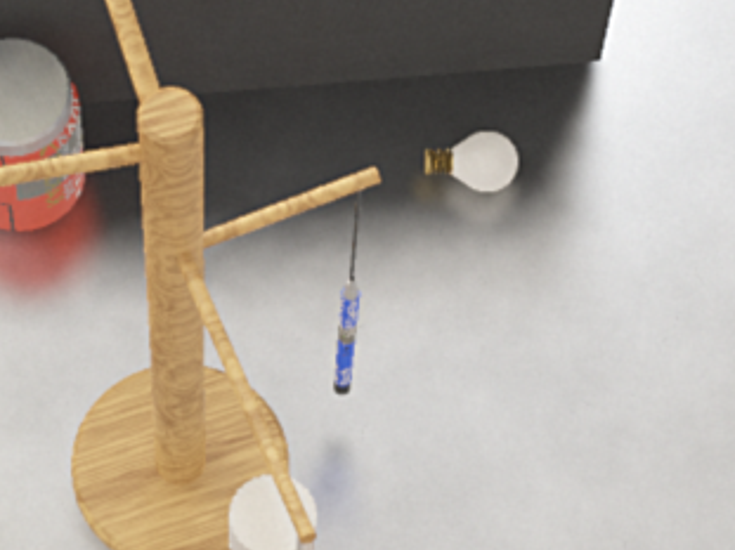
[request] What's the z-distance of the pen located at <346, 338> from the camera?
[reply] 1.5m
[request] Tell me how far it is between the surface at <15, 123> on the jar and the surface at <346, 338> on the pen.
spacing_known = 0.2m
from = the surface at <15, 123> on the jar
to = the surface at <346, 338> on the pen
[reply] 0.2m
